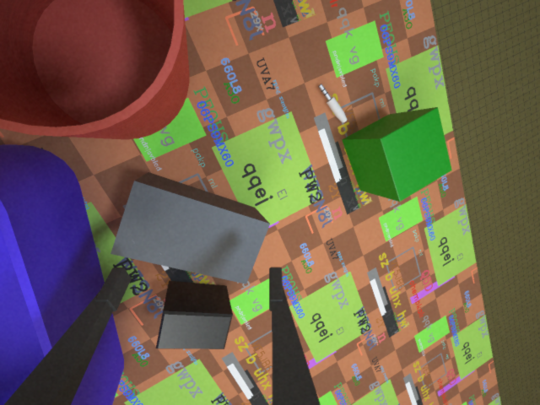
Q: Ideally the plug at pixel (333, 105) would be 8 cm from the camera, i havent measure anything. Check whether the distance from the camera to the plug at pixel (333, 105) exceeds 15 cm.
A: yes
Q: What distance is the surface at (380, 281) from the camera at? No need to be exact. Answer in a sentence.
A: It's roughly 27 cm from the lens.
